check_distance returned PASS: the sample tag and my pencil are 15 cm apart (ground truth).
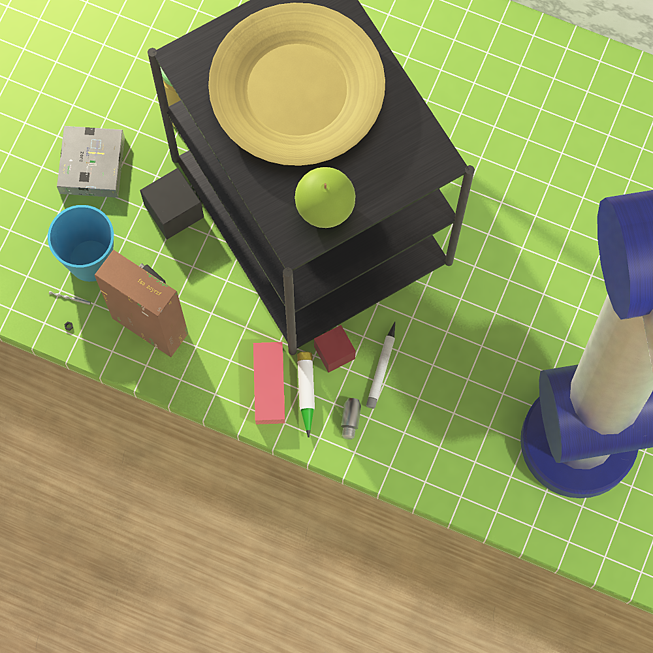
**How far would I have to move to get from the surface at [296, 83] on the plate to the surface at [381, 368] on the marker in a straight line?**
Around 41 cm.

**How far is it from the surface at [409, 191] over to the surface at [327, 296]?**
Approximately 33 cm.

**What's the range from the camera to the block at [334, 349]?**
Its depth is about 210 cm.

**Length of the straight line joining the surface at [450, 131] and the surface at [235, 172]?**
About 45 cm.

